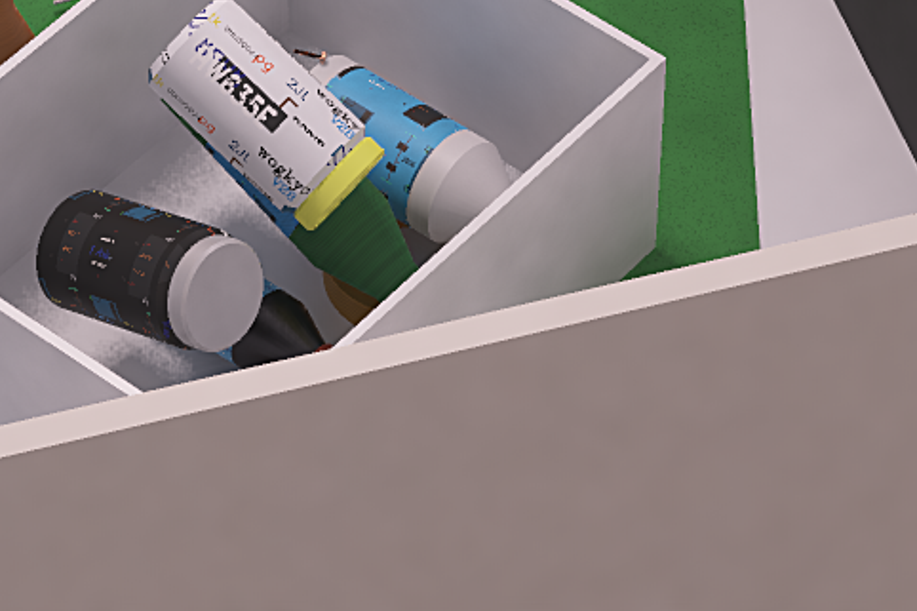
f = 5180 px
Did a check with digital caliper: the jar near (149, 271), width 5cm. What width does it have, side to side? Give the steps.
Actual size = 5.0 cm (given)
Answer: 5.0 cm
